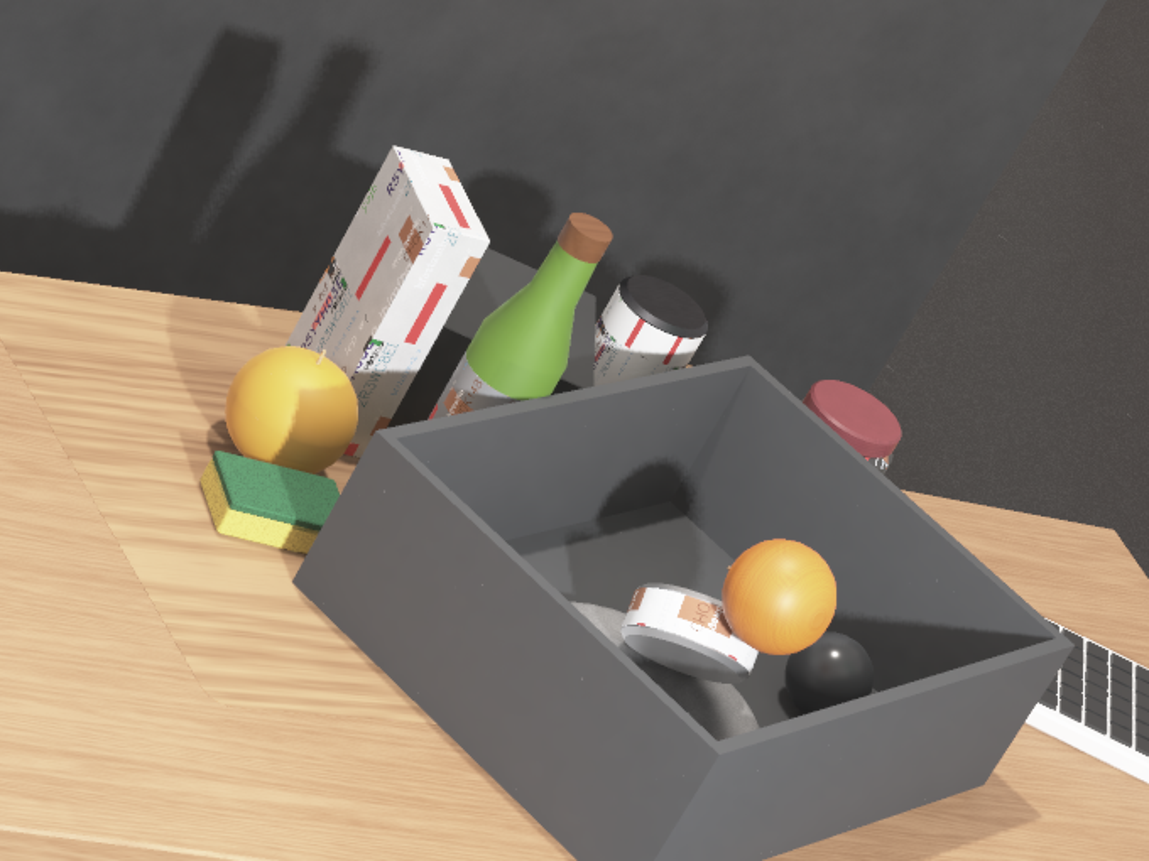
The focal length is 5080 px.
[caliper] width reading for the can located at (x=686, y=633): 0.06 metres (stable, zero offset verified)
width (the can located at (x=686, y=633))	0.06 metres.
